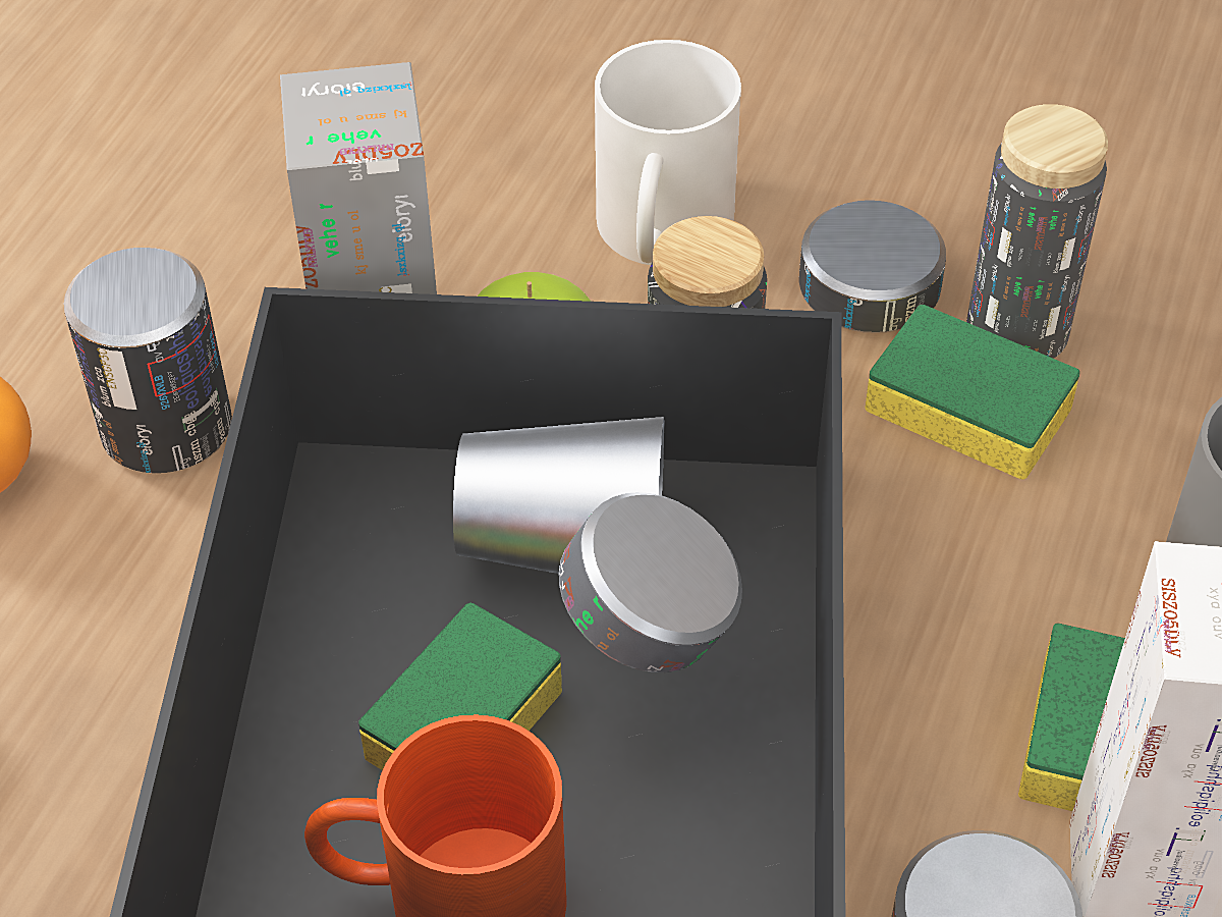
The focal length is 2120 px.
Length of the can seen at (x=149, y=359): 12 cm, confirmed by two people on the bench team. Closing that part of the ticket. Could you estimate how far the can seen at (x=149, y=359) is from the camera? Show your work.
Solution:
Real size = 12.0 cm (from the question)
Opposite edges: (124, 250), (172, 472)
Size in pixels = √((172 − 124)² + (472 − 250)²) = 227 px
Depth = focal length × real size / size in pixels = 2120 × 12.0 / 227 = 112.1 cm
